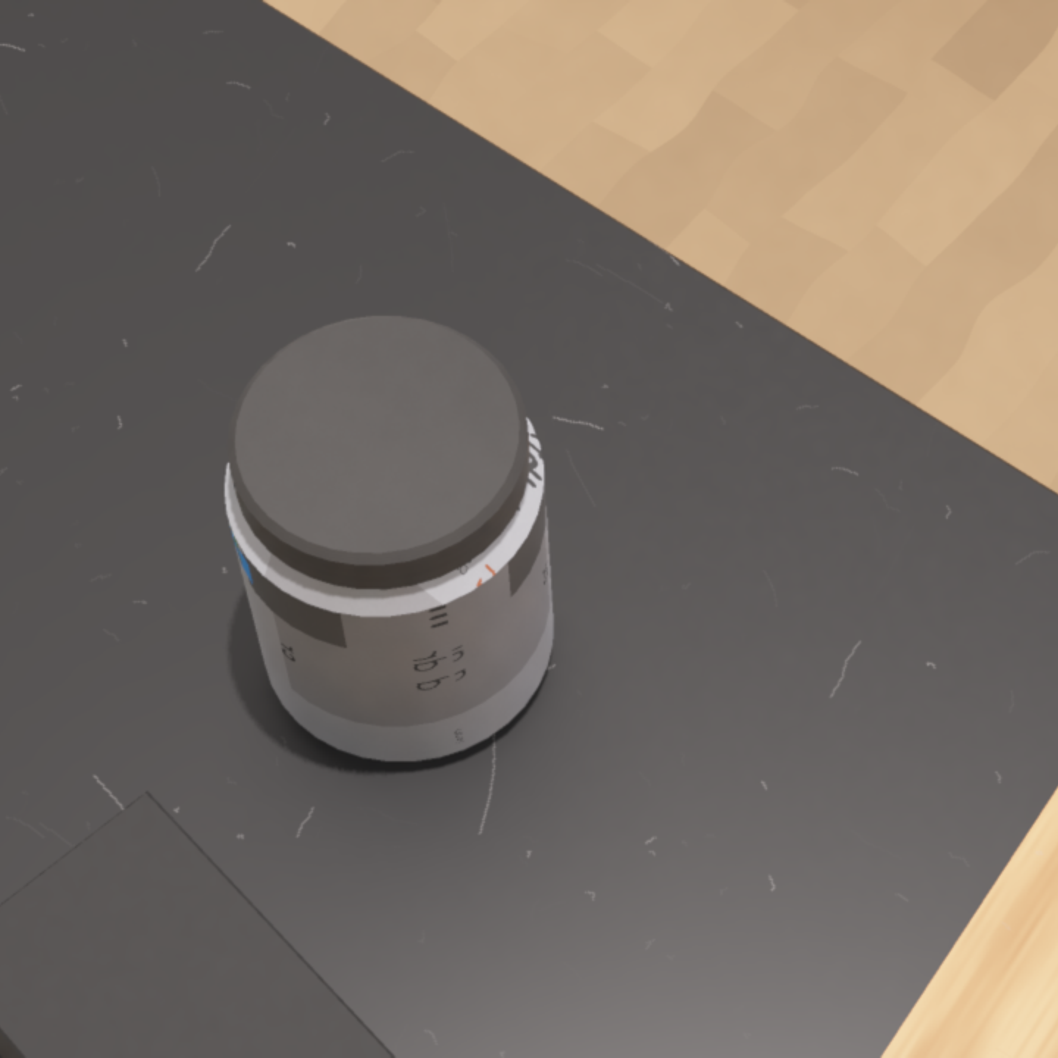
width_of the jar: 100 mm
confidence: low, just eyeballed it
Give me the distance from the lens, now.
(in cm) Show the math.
Physical span: about 7.4 cm
Opposite edges: (237, 548), (546, 529)
Span in the image = sqrt((546 - 237)^2 + (548 - 529)^2) = 310 px
Focal length: about 2680 px
Distance = focal length * physical span / span in the image = 2680 * 7.4 / 310 = 64.0 cm
